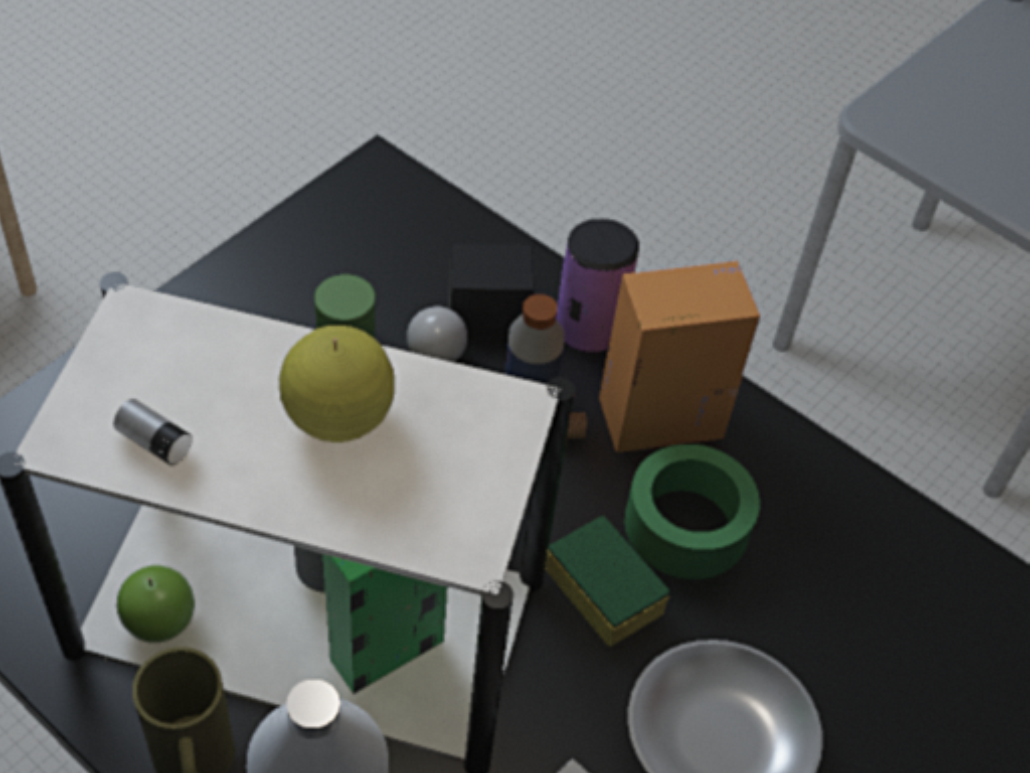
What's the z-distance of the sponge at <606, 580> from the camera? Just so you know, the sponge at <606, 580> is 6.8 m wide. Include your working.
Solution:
6.8 m can't be right, so I'll go by the picture.
Real size ≈ 6.8 cm
Endpoints: (575, 605), (637, 554)
Size in pixels = √((637 - 575)² + (605 - 554)²) = 80 px
Focal length ≈ 1470 px
Depth = focal length × real size / size in pixels = 1470 × 6.8 / 80 = 125.0 cm
